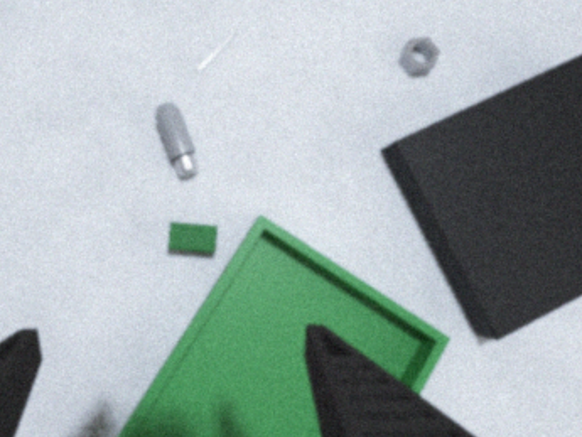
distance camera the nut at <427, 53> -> 41.8 cm
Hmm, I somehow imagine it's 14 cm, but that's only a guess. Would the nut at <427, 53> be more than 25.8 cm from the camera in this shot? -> yes
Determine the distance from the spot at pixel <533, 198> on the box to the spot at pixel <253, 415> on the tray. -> 25.7 cm
